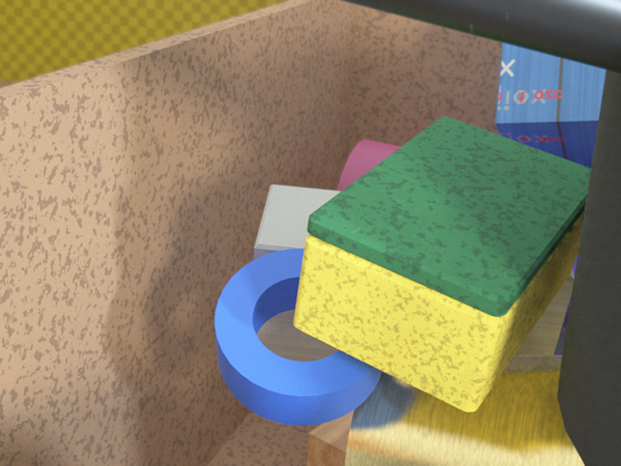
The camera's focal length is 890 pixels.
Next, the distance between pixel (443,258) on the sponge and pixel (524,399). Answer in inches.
2.6 in
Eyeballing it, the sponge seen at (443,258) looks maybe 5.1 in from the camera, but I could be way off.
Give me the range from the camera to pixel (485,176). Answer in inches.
10.6 in
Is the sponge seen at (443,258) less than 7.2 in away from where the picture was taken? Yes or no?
No
